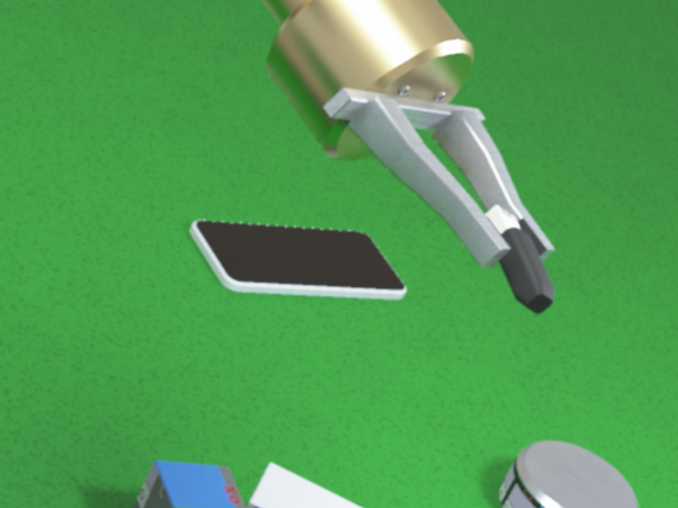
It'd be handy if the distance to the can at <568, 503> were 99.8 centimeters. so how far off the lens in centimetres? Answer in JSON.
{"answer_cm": 134.2}
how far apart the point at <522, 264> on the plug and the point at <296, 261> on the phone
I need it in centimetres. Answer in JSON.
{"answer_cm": 68.7}
